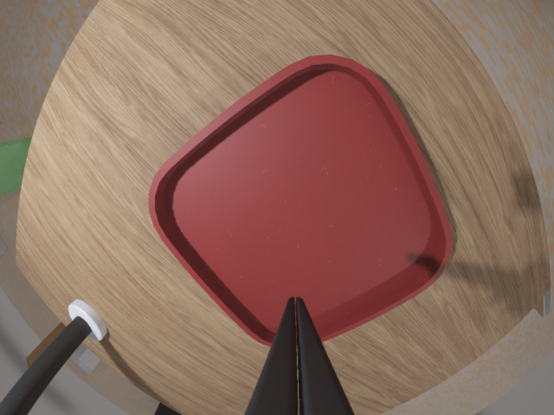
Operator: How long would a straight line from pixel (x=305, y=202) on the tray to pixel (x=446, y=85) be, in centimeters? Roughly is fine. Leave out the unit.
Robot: 19
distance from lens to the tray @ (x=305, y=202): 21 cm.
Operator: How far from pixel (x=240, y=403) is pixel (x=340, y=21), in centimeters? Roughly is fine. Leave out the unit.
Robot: 57
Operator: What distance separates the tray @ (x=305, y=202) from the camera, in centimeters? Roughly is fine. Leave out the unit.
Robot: 21
